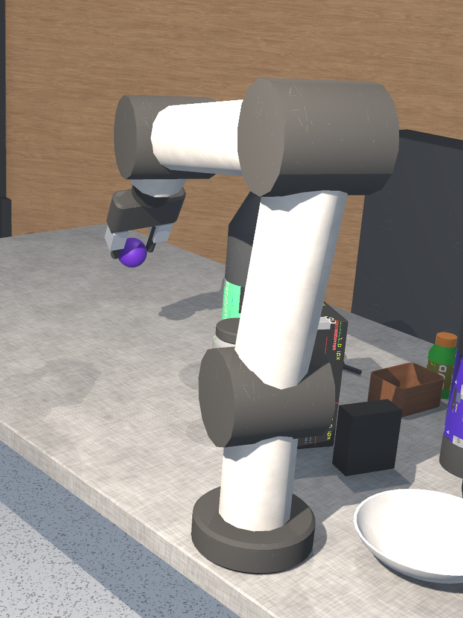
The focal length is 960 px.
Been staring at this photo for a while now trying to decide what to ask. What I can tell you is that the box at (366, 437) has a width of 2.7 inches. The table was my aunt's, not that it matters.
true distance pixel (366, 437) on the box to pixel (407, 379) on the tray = 10.1 inches
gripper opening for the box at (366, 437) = 2.7 inches
